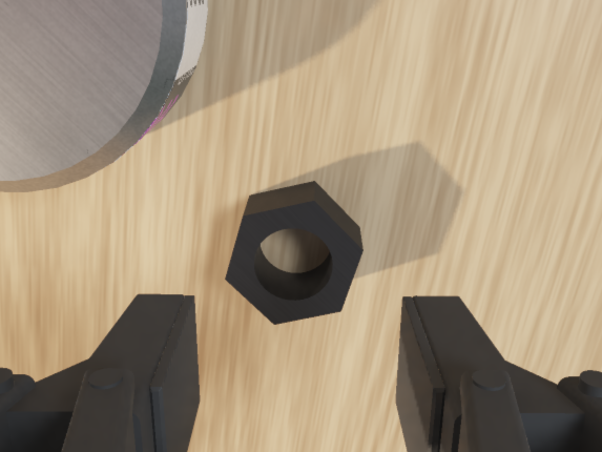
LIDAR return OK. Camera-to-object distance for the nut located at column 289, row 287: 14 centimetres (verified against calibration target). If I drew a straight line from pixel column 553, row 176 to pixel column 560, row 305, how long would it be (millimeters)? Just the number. 31
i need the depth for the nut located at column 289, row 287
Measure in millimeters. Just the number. 140
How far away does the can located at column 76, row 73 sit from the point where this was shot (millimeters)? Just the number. 105
